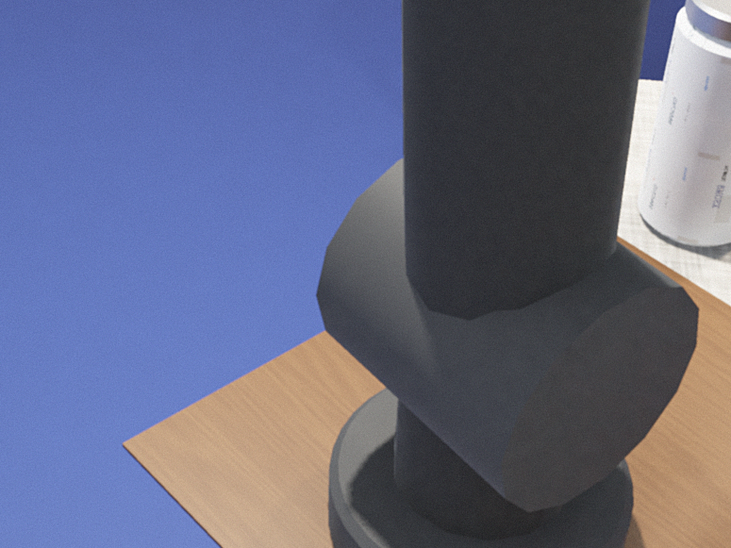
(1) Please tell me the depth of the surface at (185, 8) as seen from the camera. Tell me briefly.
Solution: 2.212 m.
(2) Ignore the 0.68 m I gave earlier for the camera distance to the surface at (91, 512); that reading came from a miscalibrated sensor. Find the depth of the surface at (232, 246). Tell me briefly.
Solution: It's 1.707 m away.
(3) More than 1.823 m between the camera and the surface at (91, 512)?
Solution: Nope.
